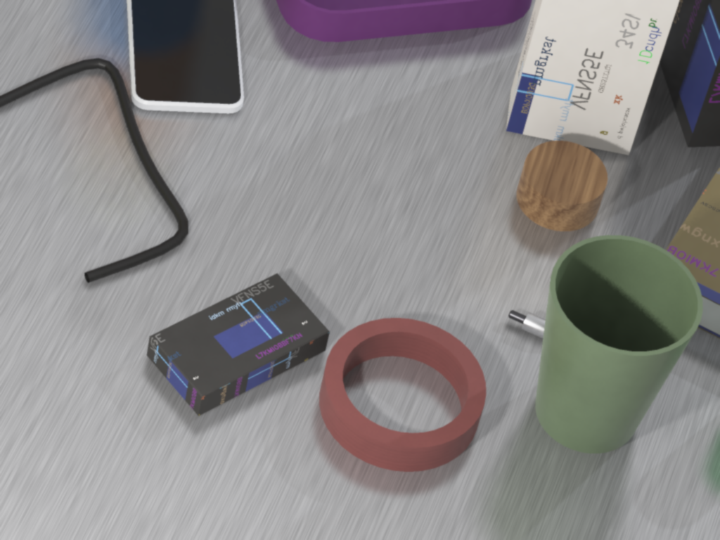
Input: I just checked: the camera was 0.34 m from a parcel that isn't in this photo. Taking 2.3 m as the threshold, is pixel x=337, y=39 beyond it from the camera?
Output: no
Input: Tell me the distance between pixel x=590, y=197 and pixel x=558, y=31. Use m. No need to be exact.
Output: approx. 0.1 m
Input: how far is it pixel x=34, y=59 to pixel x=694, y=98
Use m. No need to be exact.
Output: approx. 0.4 m
